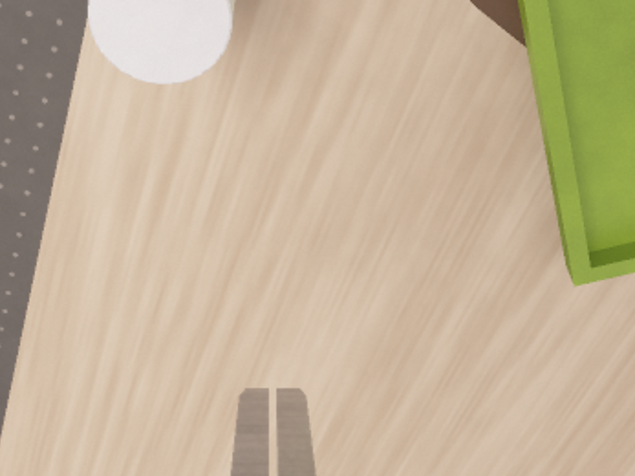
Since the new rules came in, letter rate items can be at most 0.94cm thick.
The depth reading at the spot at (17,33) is 121.2cm.
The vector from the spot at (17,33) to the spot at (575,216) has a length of 107.8cm.
